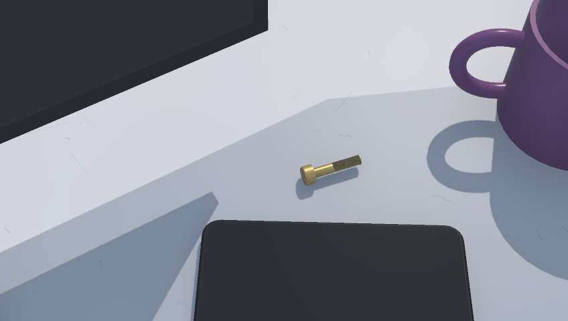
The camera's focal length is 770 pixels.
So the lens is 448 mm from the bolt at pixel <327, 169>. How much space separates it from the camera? 448 mm.
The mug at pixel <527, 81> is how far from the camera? That's 434 mm.
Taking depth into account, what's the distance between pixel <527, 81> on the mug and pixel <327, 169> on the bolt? It comes to 123 mm.
